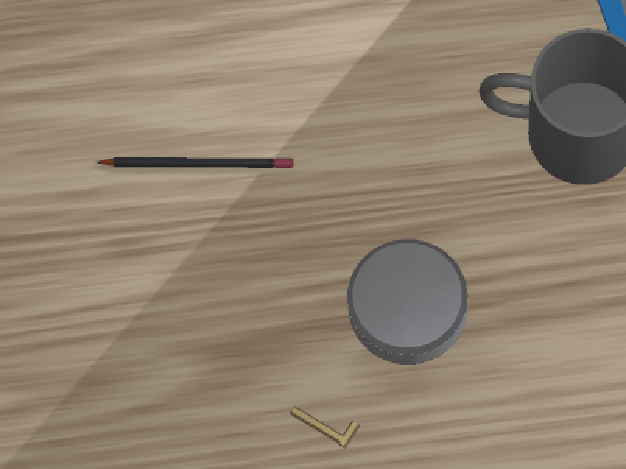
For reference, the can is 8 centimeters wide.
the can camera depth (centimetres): 210
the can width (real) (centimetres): 8
